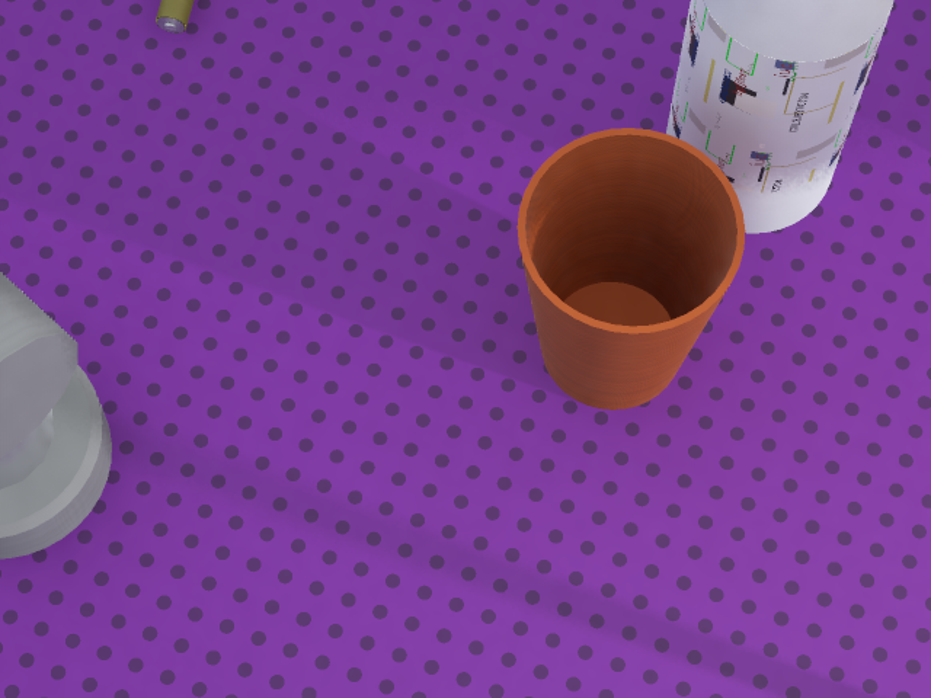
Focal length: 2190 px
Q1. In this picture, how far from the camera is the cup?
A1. In camera coordinates, the cup has a depth of 932 mm.

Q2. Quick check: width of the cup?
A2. The width across the cup works out to 84 mm.

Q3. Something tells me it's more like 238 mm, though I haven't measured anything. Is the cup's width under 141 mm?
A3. Yes

